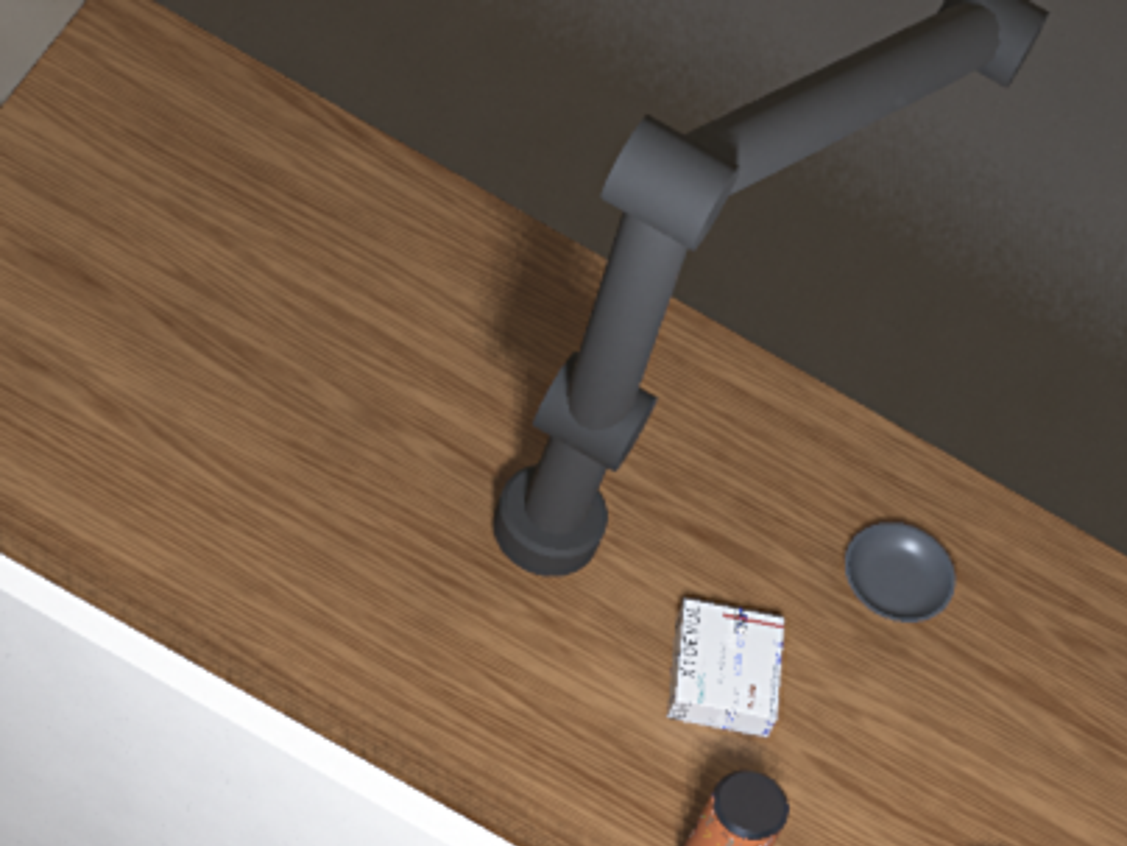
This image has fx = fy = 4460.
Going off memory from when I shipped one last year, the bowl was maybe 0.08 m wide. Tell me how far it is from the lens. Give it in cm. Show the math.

Actual size ≈ 7.9 cm
Endpoints: (846, 572), (952, 572)
Size in pixels = 952 - 846 = 106 px
Distance from the camera = focal length · actual size / size in pixels = 4460 · 7.9 / 106 = 332.4 cm
